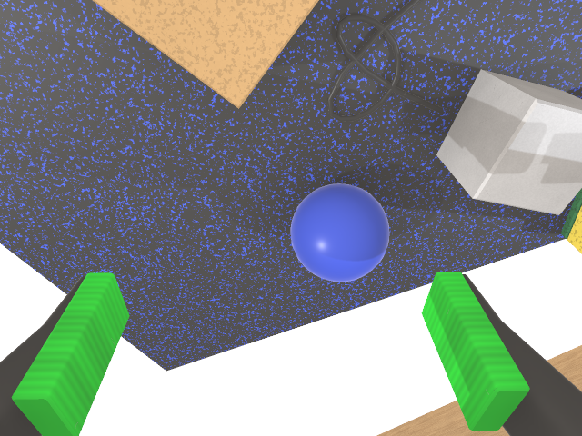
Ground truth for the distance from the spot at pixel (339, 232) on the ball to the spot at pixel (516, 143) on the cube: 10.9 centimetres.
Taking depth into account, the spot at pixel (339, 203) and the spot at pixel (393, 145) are 6.7 centimetres apart.
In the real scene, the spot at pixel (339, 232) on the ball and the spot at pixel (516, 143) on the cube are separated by 10.9 centimetres, point to point.
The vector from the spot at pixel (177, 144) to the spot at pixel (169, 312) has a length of 18.6 centimetres.
